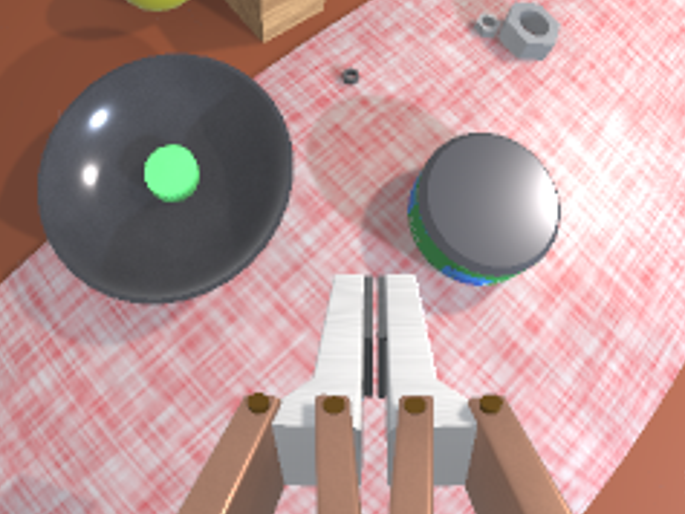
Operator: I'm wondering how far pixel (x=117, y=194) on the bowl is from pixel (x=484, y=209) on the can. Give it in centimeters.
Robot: 20.9
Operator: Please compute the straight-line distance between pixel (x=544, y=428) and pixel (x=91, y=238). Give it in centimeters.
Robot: 27.8
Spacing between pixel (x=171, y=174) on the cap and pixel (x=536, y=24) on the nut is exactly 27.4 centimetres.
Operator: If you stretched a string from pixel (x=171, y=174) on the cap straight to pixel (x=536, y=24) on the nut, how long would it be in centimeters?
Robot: 27.4
